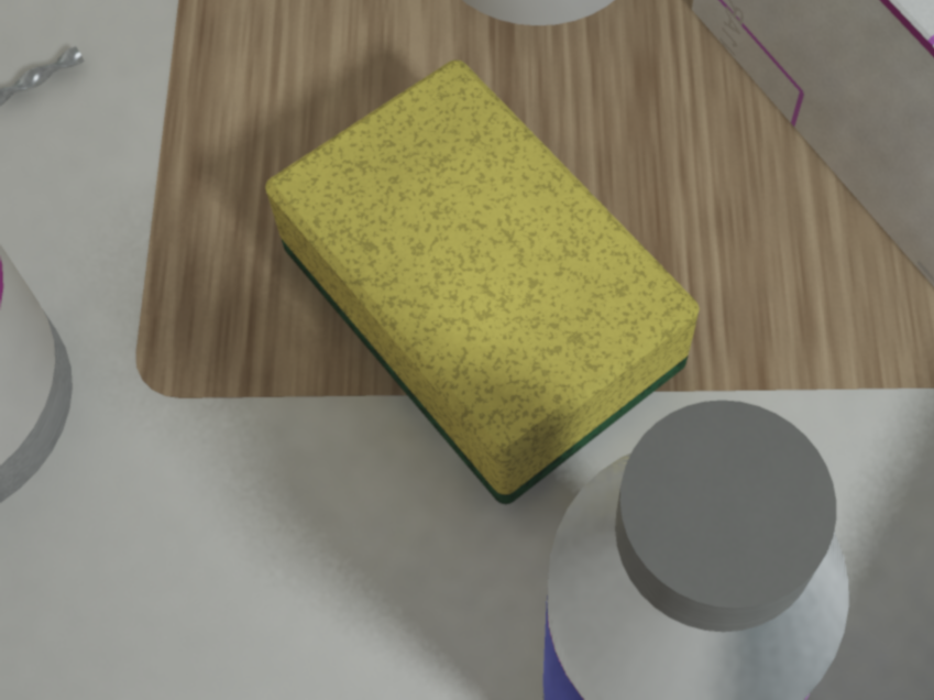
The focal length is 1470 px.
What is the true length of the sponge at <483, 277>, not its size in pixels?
approx. 9.3 cm
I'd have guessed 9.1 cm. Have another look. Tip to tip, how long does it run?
approx. 9.3 cm
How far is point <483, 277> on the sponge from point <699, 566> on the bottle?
approx. 14.1 cm
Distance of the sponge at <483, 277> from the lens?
approx. 32.9 cm
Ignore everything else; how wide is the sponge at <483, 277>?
approx. 6.3 cm
